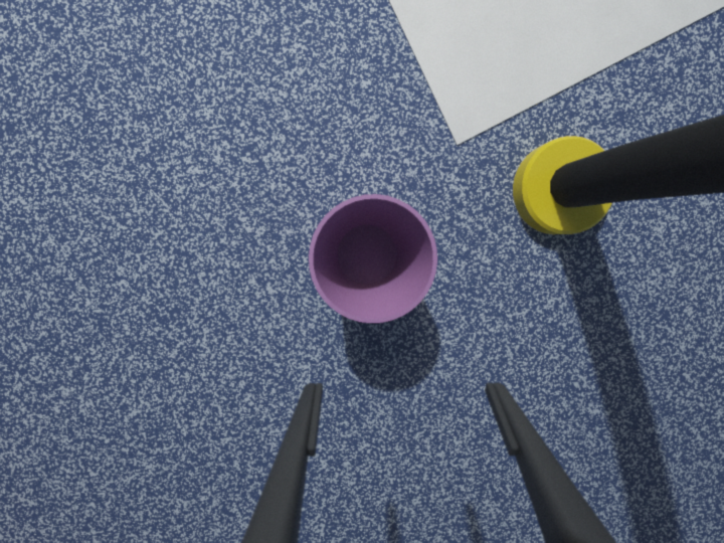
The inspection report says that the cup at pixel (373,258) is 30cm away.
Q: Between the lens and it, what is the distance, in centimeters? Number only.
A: 30
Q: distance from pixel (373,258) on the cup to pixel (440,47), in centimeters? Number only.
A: 18
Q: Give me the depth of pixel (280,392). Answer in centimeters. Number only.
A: 31
